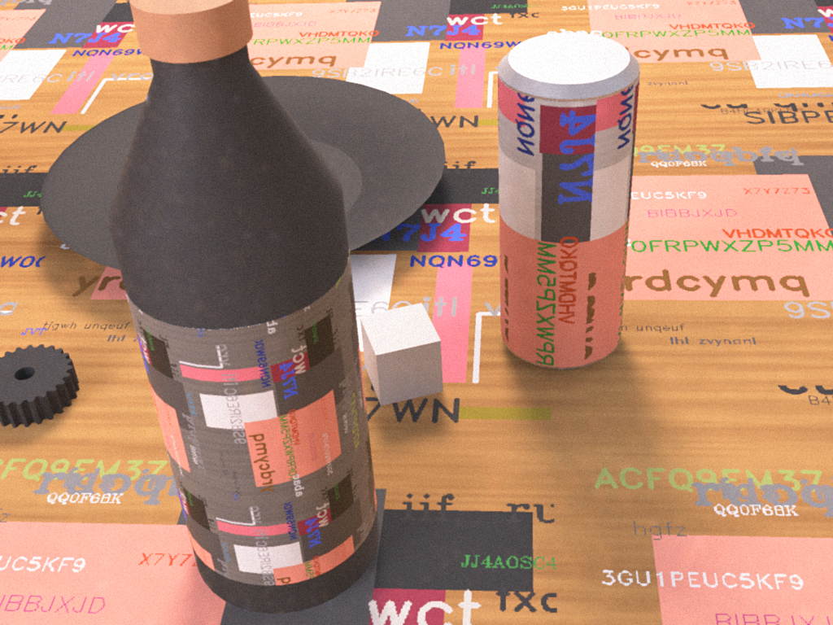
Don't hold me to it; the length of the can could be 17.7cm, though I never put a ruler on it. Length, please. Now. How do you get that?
Distance ≈ 45.4 cm
Opposite edges: (569, 32), (569, 369)
Span in pixels = 369 - 32 = 337 px
Focal length ≈ 1120 px
True span = distance × span in pixels / focal length = 45.4 × 337 / 1120 = 13.7 cm
